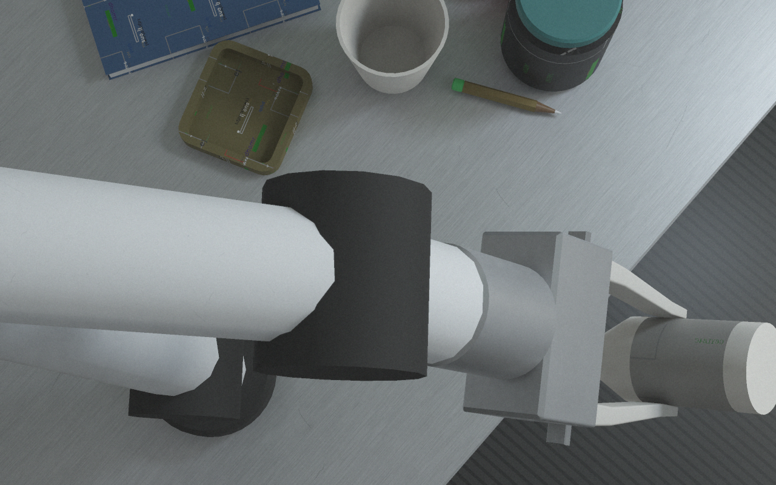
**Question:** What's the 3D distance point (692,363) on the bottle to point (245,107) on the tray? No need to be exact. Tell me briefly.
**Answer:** Roughly 0.46 meters.

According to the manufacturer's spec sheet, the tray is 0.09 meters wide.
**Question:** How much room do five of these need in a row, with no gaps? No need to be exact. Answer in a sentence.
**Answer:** That comes to 0.45 meters.

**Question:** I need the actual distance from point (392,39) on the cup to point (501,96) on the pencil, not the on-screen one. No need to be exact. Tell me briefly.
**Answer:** Straight line: 0.1 meters.

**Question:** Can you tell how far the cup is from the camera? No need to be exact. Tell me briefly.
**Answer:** 1.09 meters from the camera.

